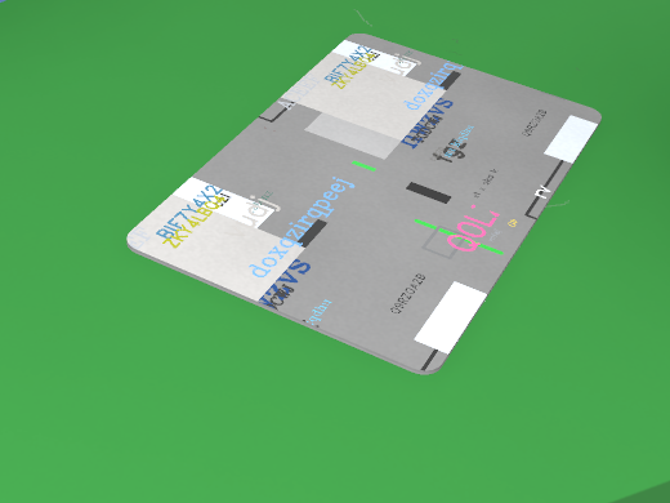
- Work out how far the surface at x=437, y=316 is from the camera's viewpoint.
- 188 mm.
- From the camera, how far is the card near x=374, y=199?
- 210 mm.
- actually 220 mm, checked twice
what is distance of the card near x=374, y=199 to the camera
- 220 mm.
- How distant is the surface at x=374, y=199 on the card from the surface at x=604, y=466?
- 65 mm.
